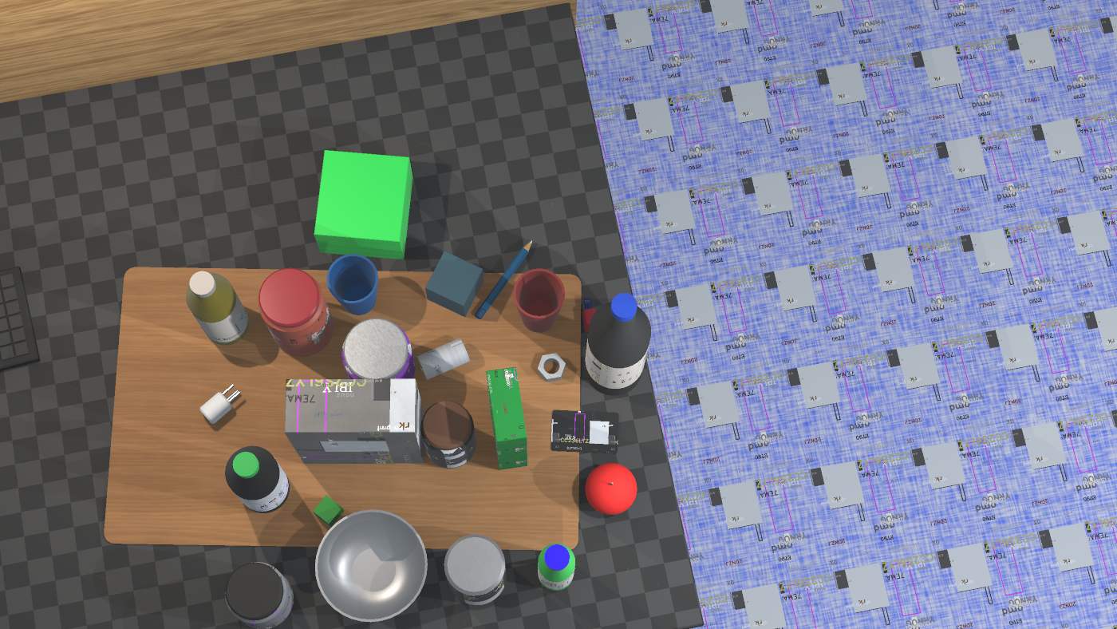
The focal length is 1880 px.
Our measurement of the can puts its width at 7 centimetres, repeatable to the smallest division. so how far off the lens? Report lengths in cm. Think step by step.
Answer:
Actual size ≈ 7.0 cm (given)
Edges: (444, 569), (505, 569)
Size in the image = 505 - 444 = 61 px
Depth = focal length × actual size / size in the image = 1880 × 7.0 / 61 = 215.7 cm
